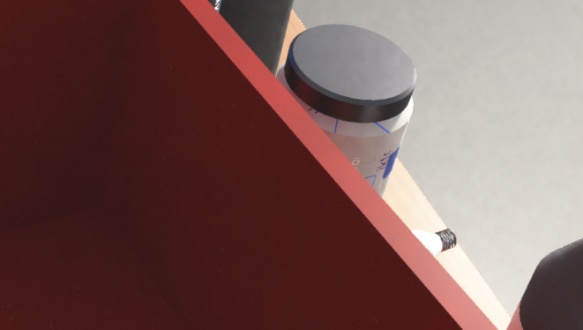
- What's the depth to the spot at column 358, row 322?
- Approximately 48.6 cm.
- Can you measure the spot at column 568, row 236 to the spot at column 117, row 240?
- Approximately 146.9 cm.
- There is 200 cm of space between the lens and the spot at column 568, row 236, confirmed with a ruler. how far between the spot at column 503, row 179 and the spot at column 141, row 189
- Approximately 152 cm.
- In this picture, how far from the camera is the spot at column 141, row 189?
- Approximately 62.3 cm.
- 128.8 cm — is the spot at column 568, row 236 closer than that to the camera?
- No.
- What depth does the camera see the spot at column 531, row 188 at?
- Approximately 207.6 cm.
